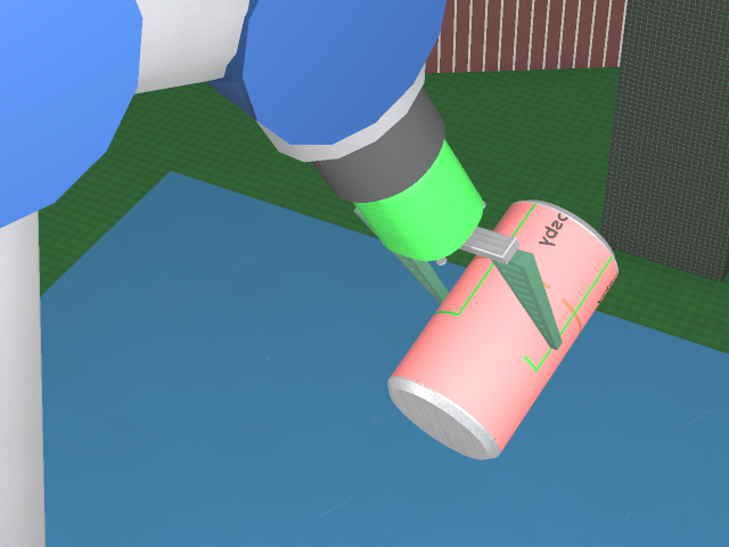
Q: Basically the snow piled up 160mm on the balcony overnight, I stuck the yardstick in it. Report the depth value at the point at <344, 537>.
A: 1095mm
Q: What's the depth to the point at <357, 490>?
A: 1130mm
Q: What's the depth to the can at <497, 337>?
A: 697mm
